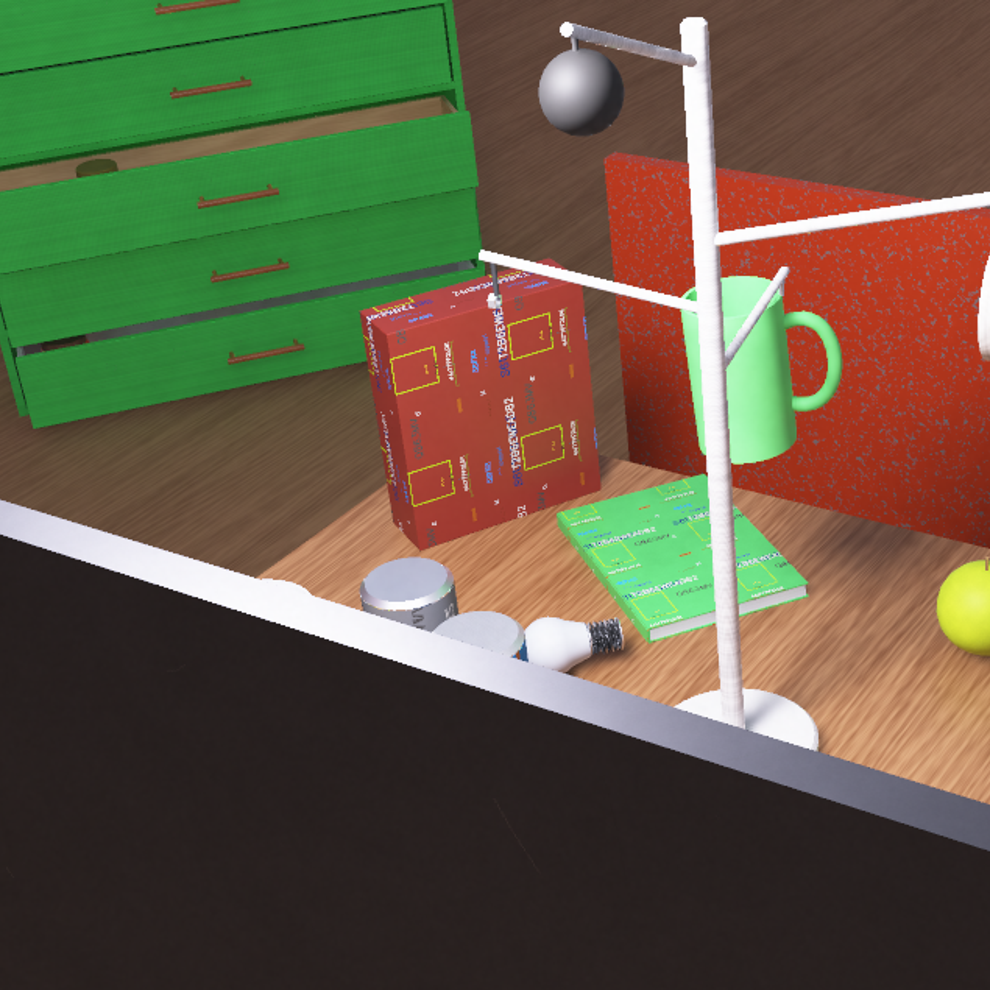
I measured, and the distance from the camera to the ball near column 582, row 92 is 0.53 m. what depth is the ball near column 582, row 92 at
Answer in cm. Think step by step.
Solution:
Distance ≈ 53.0 cm (given)
Answer: 53.0 cm
